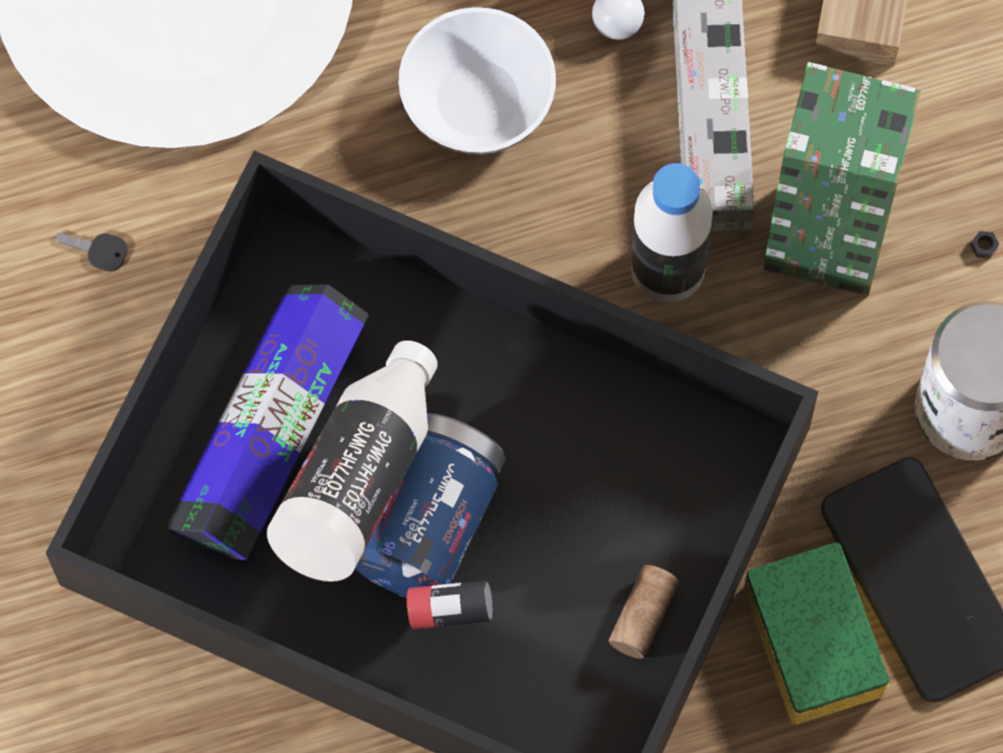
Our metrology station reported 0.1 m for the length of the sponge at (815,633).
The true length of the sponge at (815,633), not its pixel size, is 0.1 m.
